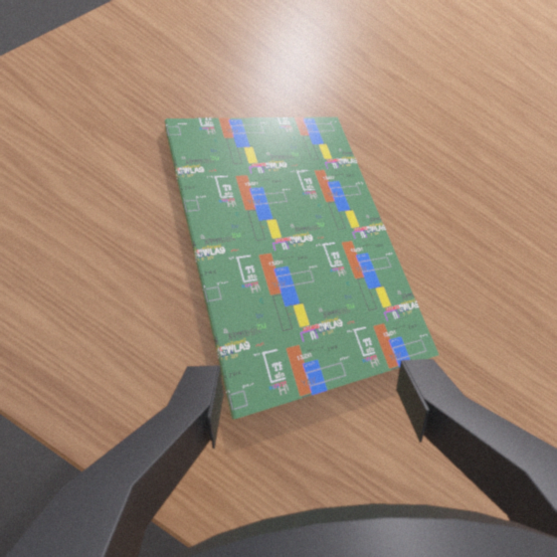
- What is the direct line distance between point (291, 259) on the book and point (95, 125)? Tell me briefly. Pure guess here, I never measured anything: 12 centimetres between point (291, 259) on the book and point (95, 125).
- It comes to 17.1 centimetres.
